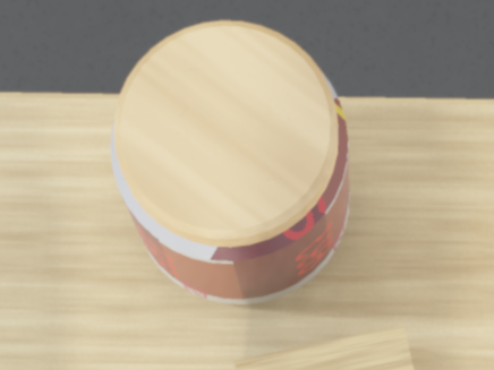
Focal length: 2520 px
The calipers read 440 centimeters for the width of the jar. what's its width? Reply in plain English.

It looks closer to 6.3 centimeters, so I'd double-check that 440 centimeters.

